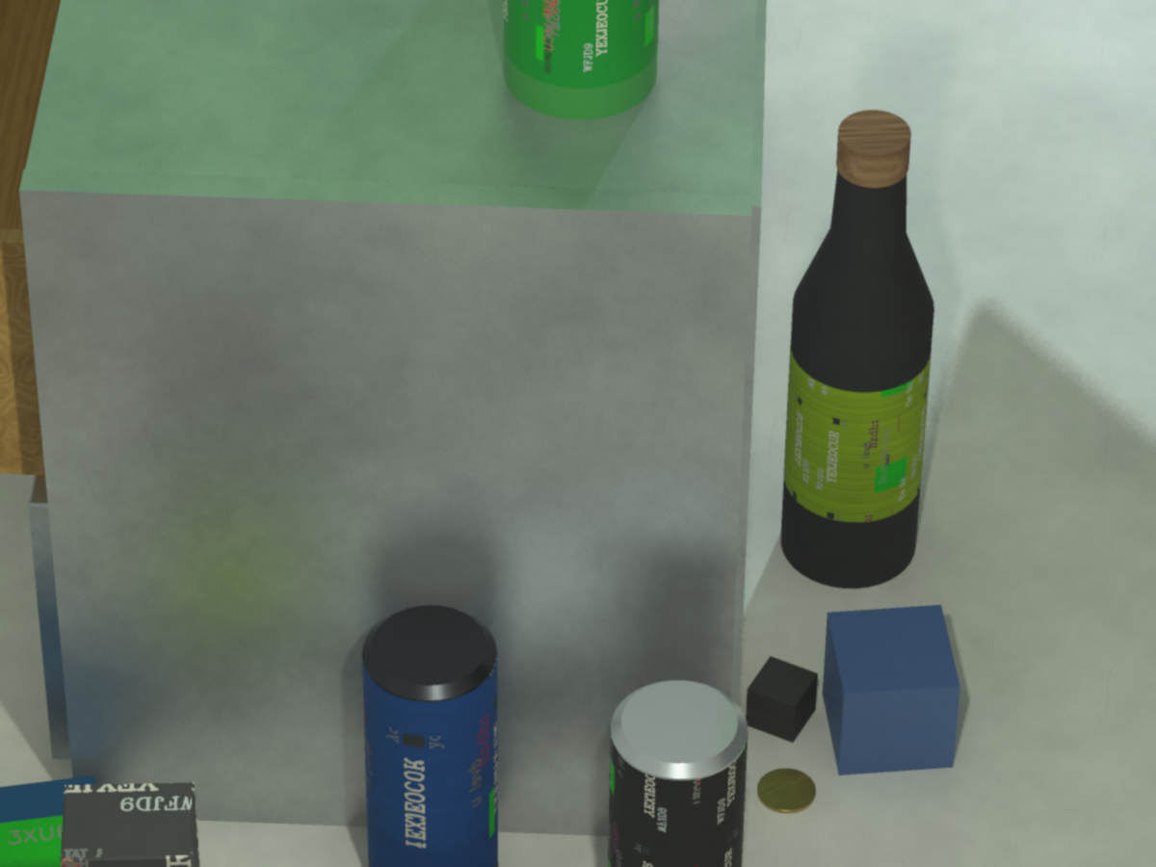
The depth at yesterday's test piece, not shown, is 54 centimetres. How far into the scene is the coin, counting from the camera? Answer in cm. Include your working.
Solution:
Real span ≈ 2.4 cm
Opposite edges: (757, 790), (815, 790)
Apparent span = 815 - 757 = 58 px
Focal length ≈ 4720 px
Depth = focal length · real span / apparent span = 4720 · 2.4 / 58 = 195.3 cm
